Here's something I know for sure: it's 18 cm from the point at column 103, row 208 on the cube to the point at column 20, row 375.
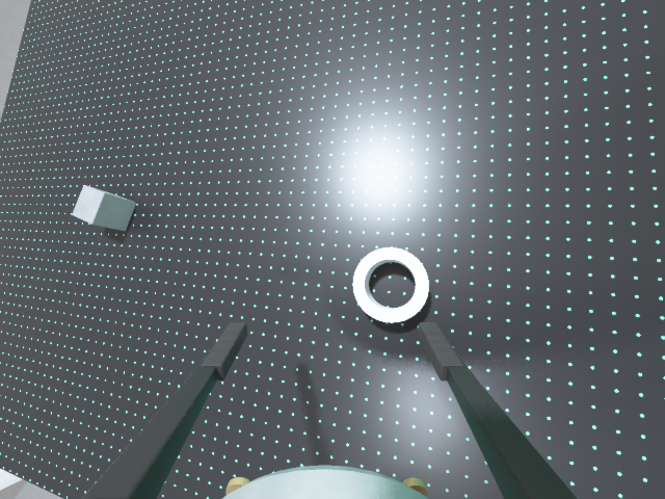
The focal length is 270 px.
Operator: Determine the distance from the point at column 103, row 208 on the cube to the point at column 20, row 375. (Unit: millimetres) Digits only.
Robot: 180
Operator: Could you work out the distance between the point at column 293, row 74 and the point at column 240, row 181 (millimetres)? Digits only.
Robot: 90
